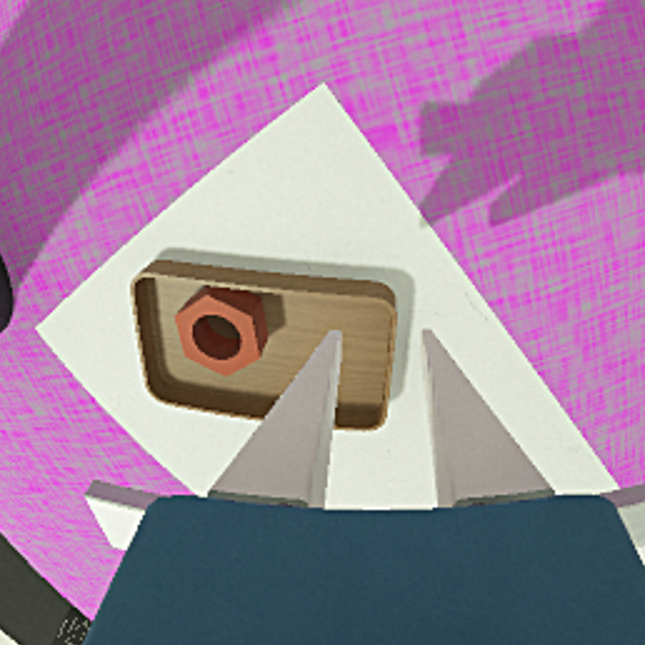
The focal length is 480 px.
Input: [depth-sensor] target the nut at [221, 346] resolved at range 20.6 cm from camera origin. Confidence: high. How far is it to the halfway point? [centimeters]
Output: 10.3 cm.
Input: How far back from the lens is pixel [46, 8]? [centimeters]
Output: 15.4 cm.
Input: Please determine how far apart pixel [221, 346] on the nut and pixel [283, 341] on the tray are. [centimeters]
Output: 2.7 cm.
